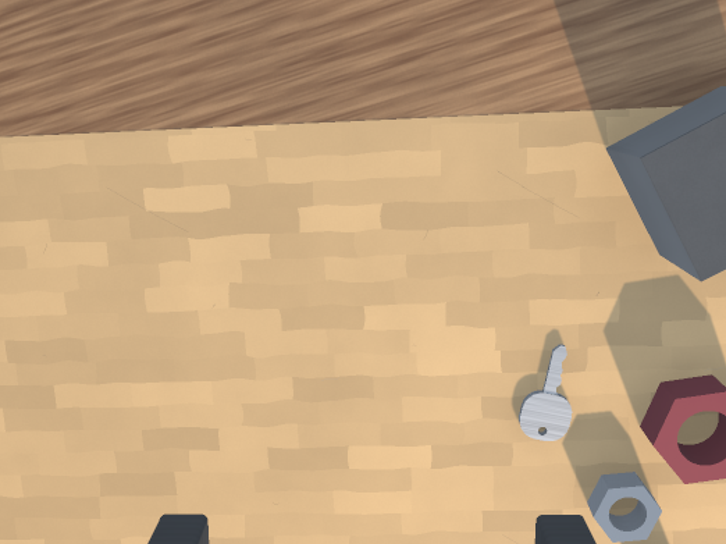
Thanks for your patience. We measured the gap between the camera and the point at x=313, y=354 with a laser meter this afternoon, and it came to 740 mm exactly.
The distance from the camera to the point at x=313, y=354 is 740 mm.
